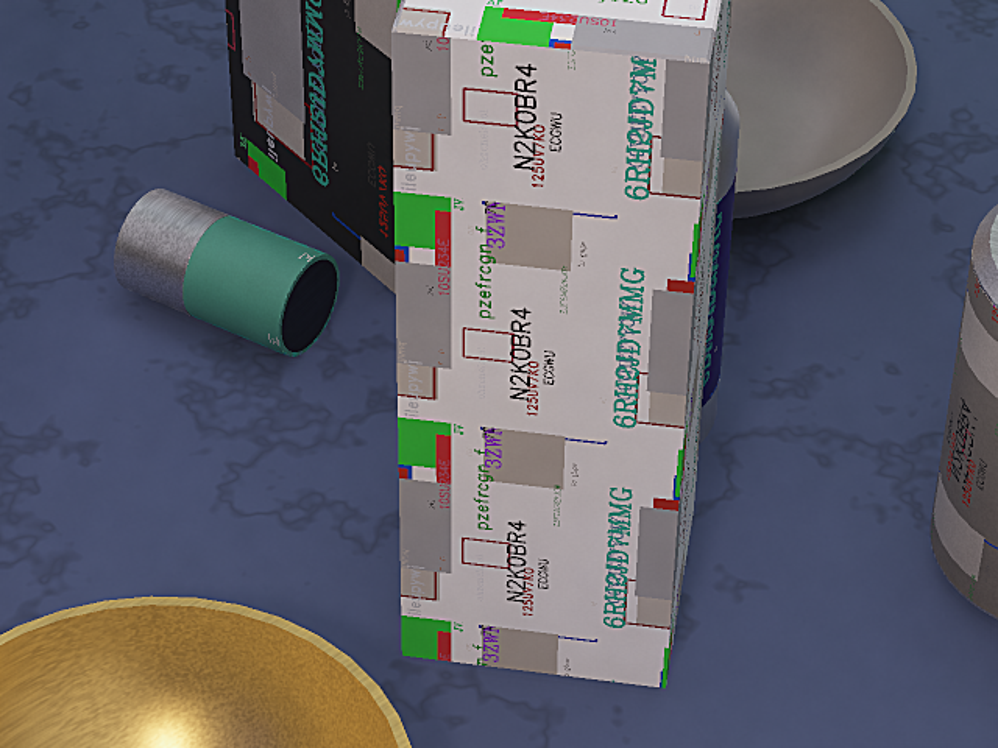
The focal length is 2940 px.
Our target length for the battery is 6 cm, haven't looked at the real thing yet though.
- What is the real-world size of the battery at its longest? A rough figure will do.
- approx. 7 cm
